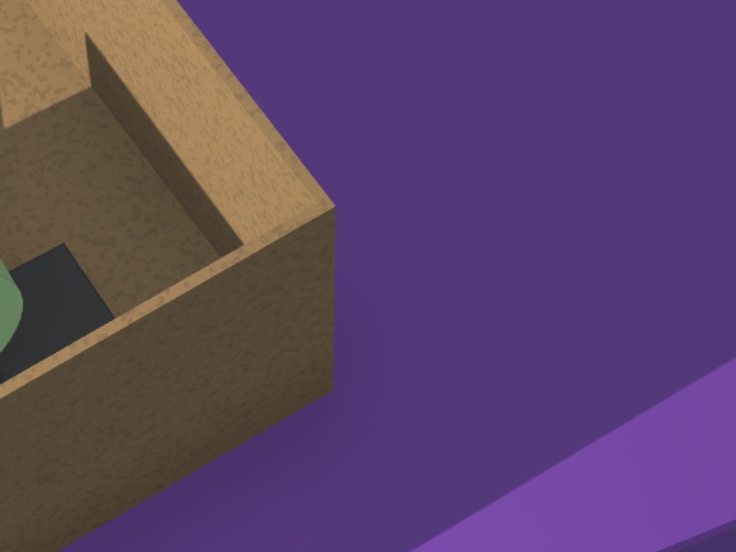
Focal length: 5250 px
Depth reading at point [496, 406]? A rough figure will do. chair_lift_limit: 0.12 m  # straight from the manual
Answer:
1.7 m
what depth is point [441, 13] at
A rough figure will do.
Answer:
1.8 m
